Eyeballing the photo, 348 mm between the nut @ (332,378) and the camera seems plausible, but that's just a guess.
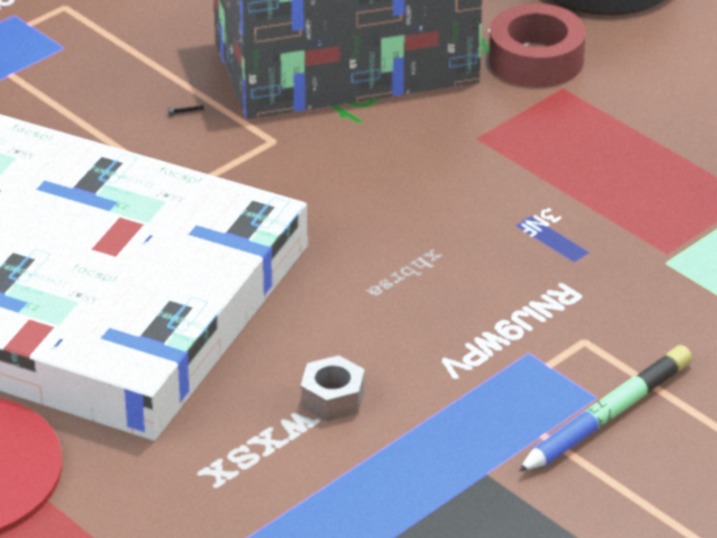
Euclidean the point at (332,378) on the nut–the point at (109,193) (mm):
153
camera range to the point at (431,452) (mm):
1181
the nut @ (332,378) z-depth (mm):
1210
